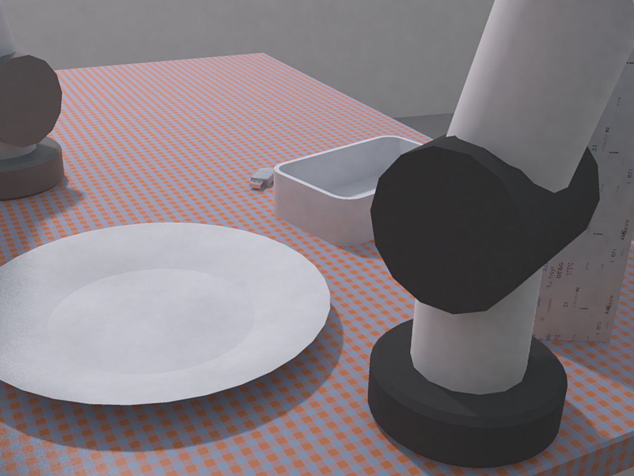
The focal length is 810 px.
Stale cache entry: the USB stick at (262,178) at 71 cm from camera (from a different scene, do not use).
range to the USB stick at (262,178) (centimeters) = 82
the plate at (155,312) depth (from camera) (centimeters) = 58.5
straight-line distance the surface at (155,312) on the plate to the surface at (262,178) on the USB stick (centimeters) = 26.9
